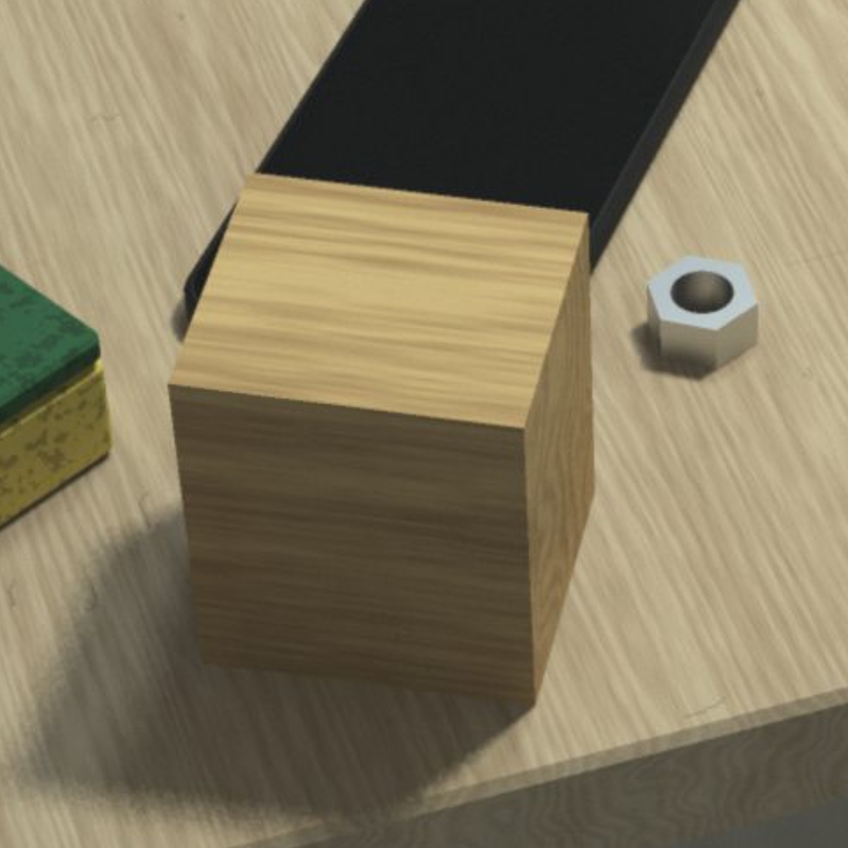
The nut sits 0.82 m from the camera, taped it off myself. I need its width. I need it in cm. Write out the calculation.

Distance from the camera = 82.0 cm (your figure)
Endpoints: (647, 312), (757, 312)
Apparent span = 757 - 647 = 110 px
Focal length ~ 4310 px
Real span = distance from the camera * apparent span / focal length = 82.0 * 110 / 4310 = 2.1 cm
